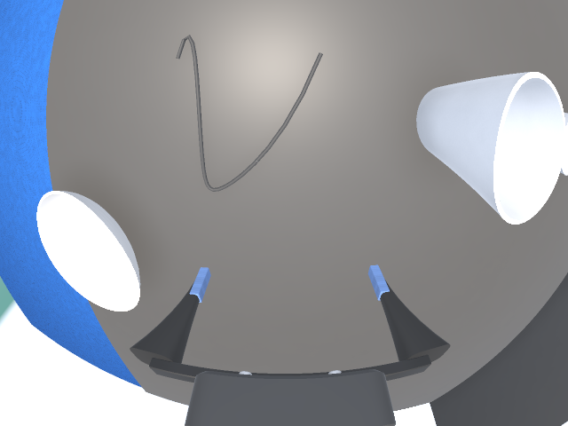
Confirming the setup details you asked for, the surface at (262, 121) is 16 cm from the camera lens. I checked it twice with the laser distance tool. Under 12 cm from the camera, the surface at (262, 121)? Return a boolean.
False
